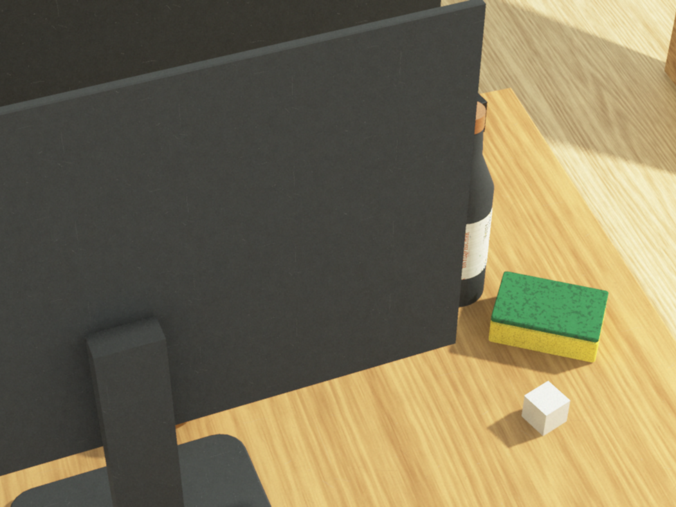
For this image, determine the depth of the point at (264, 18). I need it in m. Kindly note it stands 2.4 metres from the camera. 2.4 metres
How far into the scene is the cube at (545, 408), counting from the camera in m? 1.737 metres
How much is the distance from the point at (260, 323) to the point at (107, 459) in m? 0.205 metres
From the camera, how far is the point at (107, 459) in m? 1.492 metres
